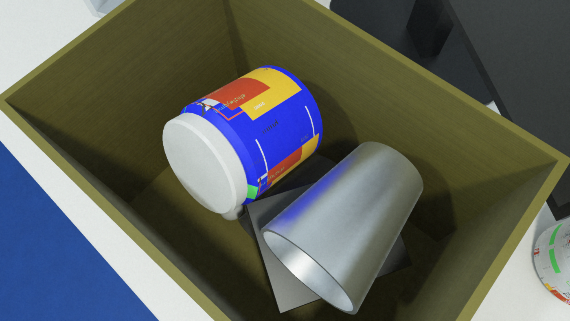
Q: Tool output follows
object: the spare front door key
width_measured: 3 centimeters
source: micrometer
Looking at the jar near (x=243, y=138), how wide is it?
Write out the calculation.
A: Depth ≈ 30.3 cm
Endpoints: (219, 88), (271, 186)
Size in pixels = √((271 - 219)² + (186 - 88)²) = 111 px
Focal length ≈ 400 px
Real size = depth × size in pixels / focal length = 30.3 × 111 / 400 = 8.4 cm
